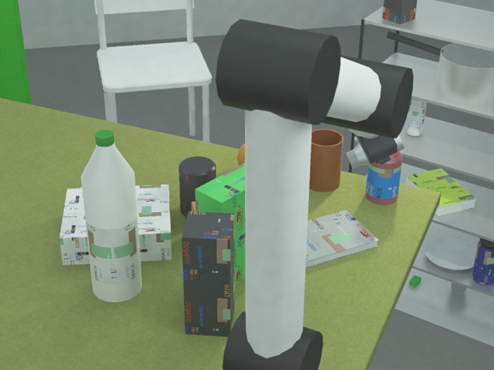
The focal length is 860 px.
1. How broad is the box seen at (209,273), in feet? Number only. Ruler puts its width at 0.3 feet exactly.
0.3
